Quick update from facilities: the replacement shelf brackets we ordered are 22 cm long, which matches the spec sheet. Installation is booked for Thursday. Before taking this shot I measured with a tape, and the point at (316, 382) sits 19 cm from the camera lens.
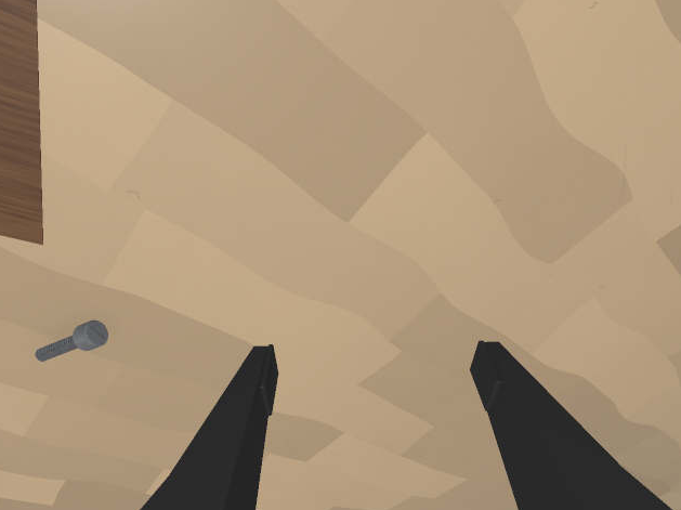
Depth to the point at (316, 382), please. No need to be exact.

19 cm

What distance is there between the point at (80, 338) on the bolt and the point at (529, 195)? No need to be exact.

19 cm

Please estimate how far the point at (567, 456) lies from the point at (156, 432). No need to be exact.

21 cm

